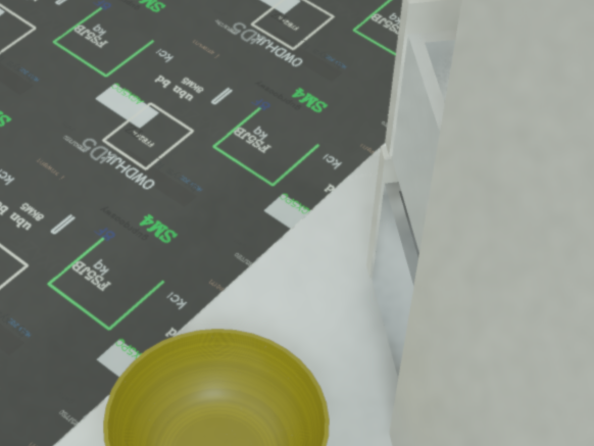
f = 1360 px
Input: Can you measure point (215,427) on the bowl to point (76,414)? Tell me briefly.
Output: 744 mm
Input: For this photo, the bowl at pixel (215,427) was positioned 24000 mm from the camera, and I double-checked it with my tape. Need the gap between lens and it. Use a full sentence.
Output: It looks closer to 911 mm, so I'd double-check that 24000 mm.
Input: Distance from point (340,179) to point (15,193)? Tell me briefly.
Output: Approximately 440 mm.
